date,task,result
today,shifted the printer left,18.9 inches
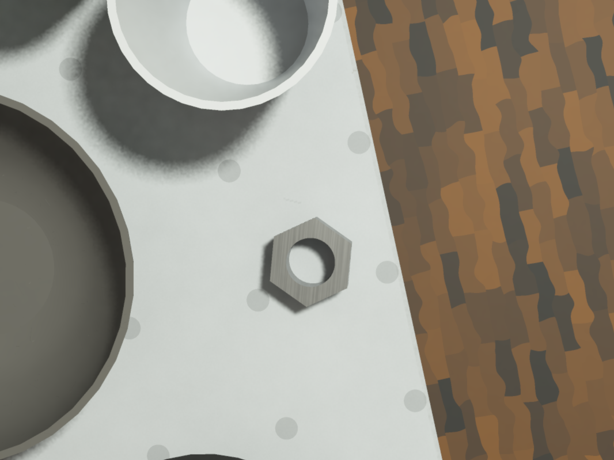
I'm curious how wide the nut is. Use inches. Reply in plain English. The physical width of the nut comes out to 1.5 inches.
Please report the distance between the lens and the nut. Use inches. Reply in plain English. Along the camera's viewing axis, the nut is 19.5 inches out.
